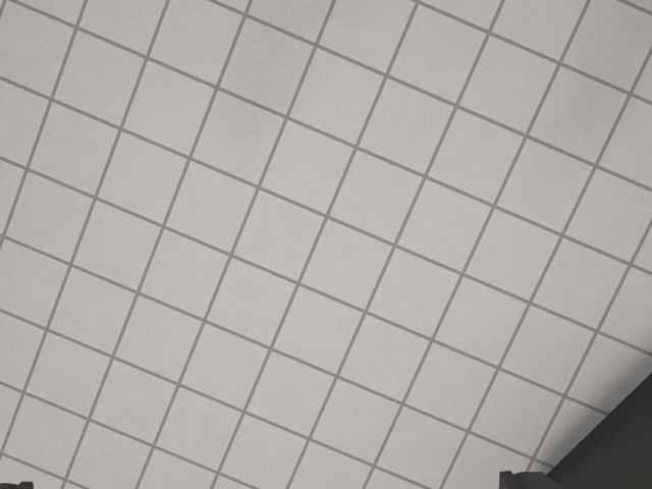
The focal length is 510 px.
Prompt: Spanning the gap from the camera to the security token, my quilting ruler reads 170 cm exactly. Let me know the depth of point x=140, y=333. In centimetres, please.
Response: about 16.9 cm

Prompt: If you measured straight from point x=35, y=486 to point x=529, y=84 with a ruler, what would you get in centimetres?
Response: about 21.1 cm

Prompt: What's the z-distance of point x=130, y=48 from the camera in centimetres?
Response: about 15.9 cm

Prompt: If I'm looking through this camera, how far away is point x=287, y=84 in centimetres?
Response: about 15.9 cm

